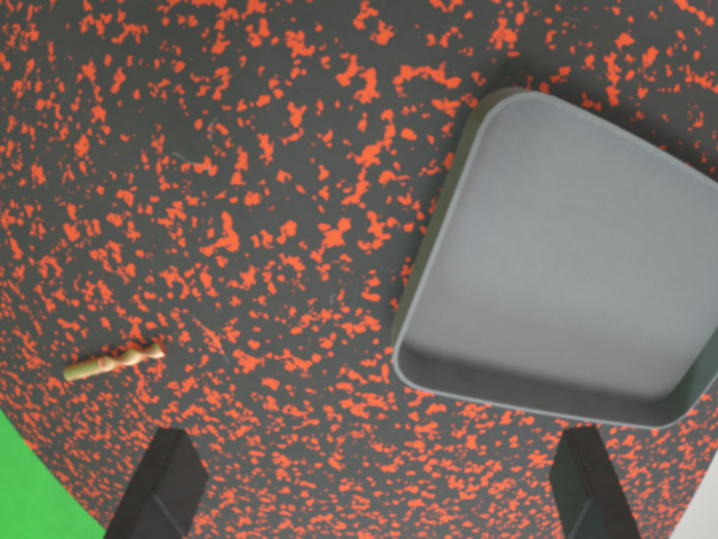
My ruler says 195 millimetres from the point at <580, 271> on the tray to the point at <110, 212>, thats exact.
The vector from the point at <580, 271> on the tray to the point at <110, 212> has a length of 195 millimetres.
